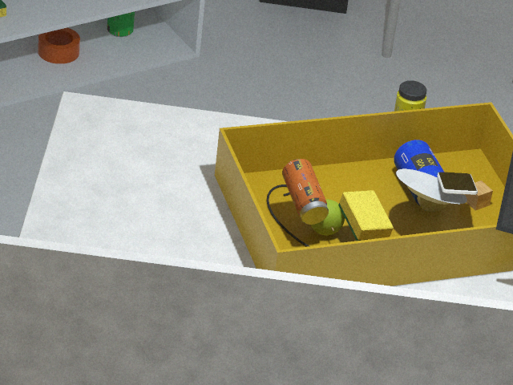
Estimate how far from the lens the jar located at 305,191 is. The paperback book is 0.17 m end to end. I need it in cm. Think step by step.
Physical span ≈ 13.5 cm
Edge pixels: (293, 160), (318, 222)
Span in pixels = sqrt((318 - 293)^2 + (222 - 160)^2) = 67 px
Focal length ≈ 1940 px
Distance = focal length * physical span / span in pixels = 1940 * 13.5 / 67 = 390.9 cm
